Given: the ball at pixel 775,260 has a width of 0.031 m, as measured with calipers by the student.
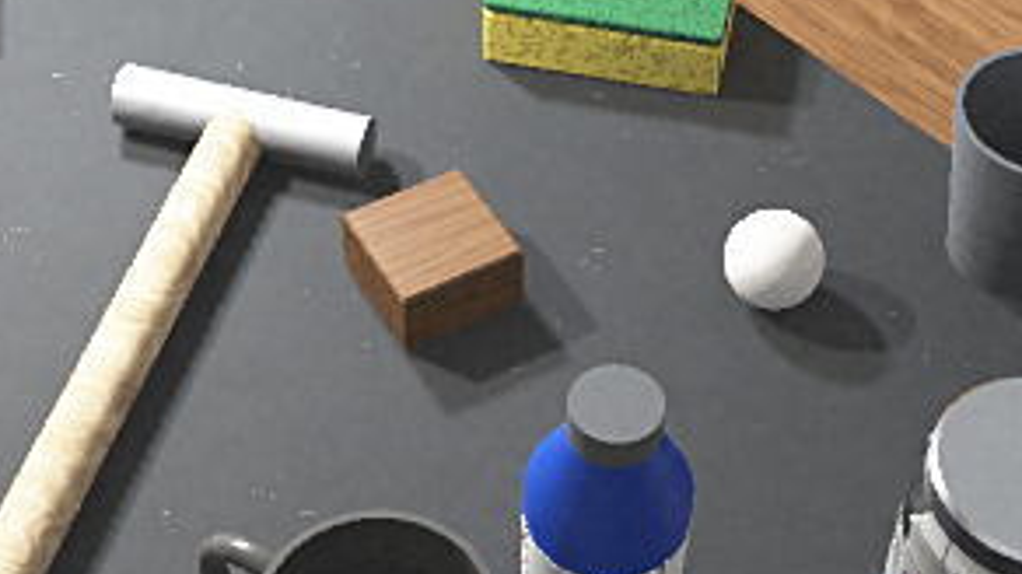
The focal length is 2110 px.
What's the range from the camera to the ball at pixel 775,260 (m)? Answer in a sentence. It's 0.665 m away.
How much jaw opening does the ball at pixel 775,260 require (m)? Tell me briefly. 0.031 m, as you mentioned.
